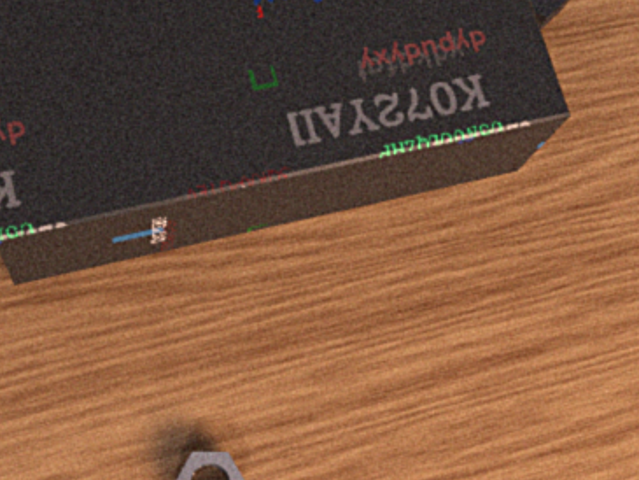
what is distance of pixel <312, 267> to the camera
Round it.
31cm.
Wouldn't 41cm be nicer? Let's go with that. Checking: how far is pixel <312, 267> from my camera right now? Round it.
31cm.
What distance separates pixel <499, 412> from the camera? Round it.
31cm.
